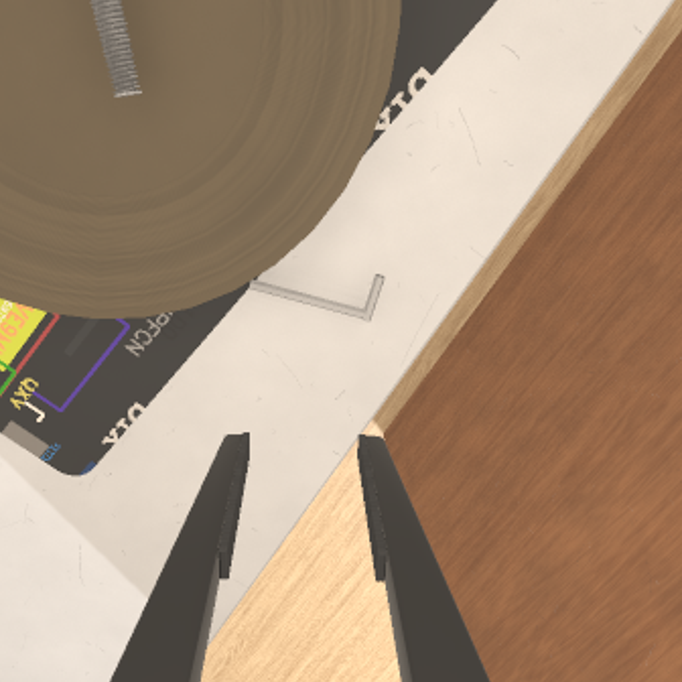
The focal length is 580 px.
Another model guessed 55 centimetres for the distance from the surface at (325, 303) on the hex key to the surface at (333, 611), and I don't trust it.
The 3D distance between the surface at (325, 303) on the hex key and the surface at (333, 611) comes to 119.9 centimetres.
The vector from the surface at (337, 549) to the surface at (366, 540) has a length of 6.3 centimetres.
